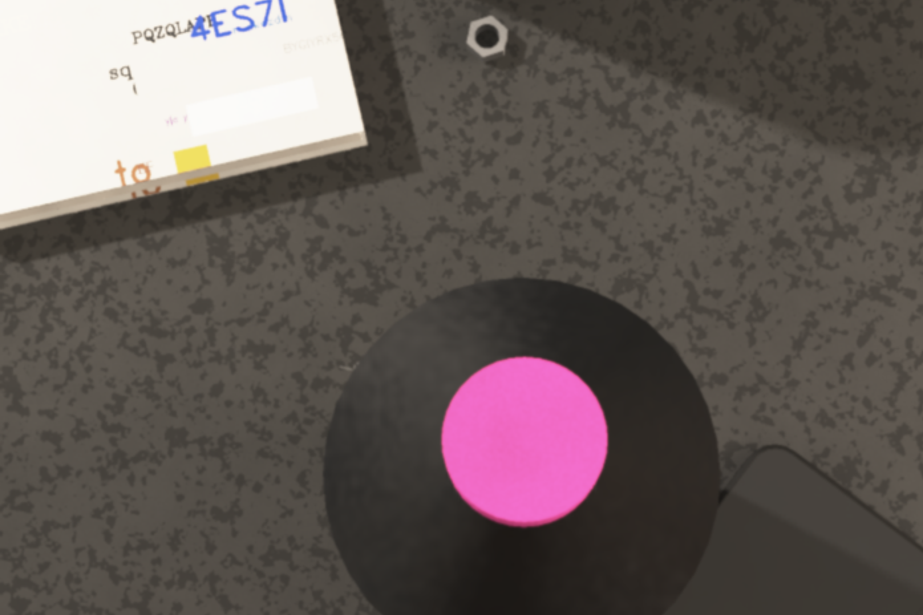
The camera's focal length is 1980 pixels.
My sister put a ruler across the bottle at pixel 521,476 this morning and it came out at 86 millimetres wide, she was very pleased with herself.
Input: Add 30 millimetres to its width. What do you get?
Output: 116 millimetres
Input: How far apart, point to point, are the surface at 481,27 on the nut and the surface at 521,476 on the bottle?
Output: roughly 354 millimetres
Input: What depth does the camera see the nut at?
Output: roughly 678 millimetres
